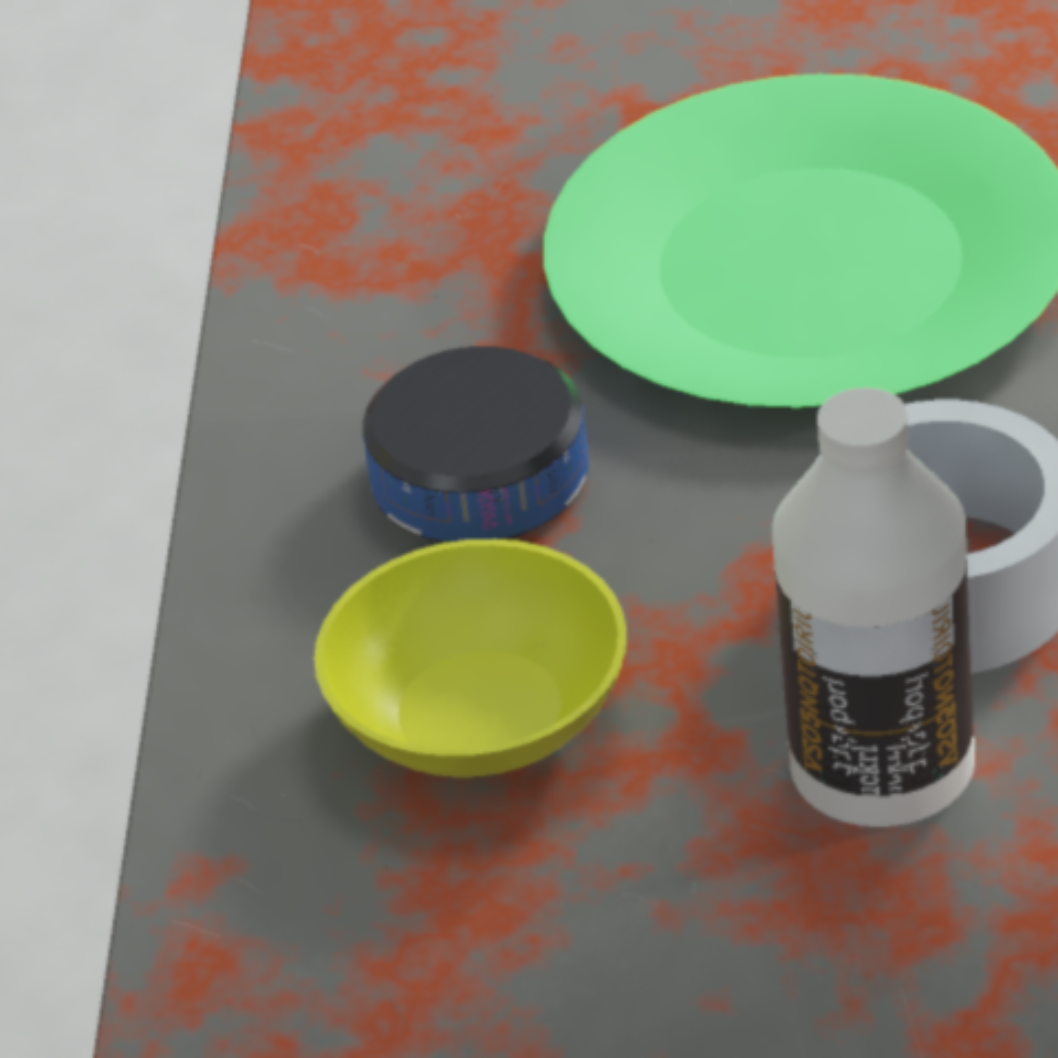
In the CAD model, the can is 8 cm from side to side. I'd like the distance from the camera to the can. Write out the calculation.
Actual size ≈ 8.0 cm (as stated)
Opposite edges: (365, 448), (585, 438)
Size in the image = √((585 - 365)² + (448 - 438)²) = 220 px
Focal length ≈ 4480 px
Depth = focal length · actual size / size in the image = 4480 · 8.0 / 220 = 162.9 cm
